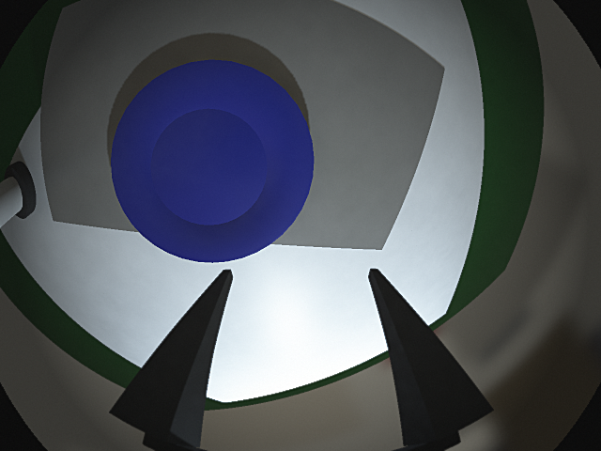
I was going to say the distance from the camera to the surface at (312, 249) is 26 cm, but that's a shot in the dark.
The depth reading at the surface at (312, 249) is 29 cm.
